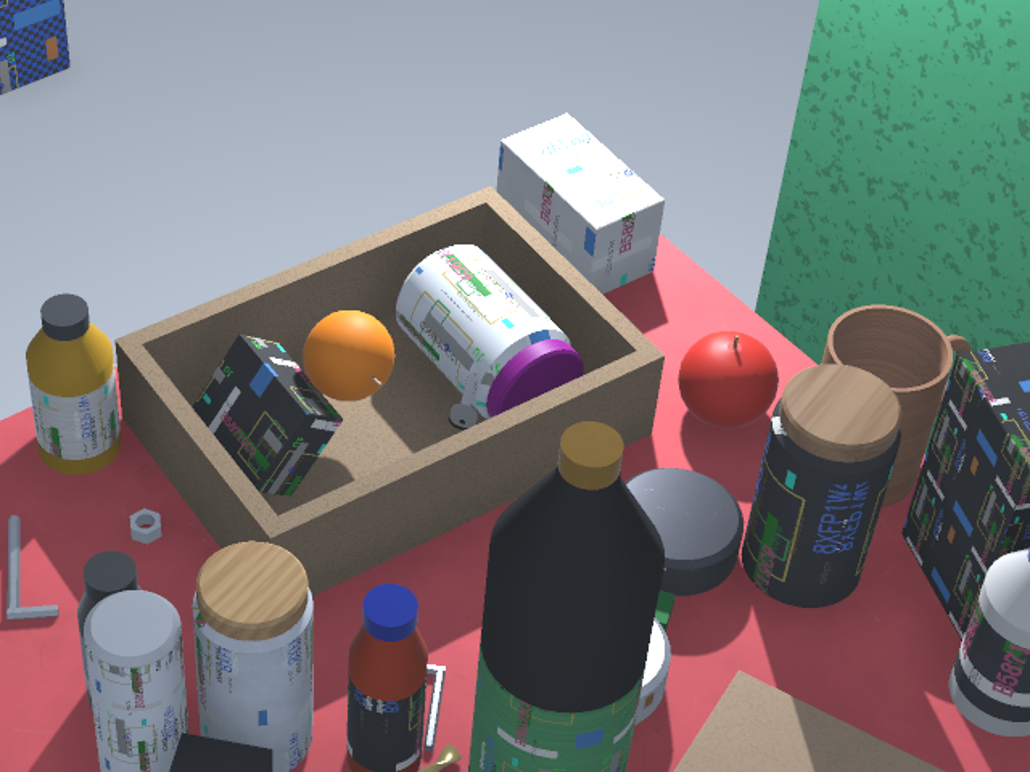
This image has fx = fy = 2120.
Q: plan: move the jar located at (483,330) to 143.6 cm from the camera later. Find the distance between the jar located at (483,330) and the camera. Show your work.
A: Physical span ≈ 7.5 cm
Endpoints: (442, 373), (525, 296)
Apparent span = √((525 − 442)² + (373 − 296)²) = 113 px
Depth = focal length × physical span / apparent span = 2120 × 7.5 / 113 = 140.7 cm
